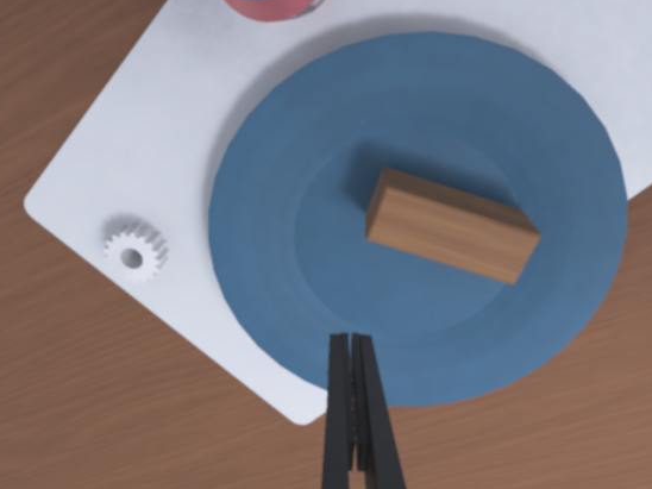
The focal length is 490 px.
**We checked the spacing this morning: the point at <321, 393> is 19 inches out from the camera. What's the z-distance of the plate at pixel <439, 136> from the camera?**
14.2 inches

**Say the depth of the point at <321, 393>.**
19 inches

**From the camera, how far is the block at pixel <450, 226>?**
13.3 inches

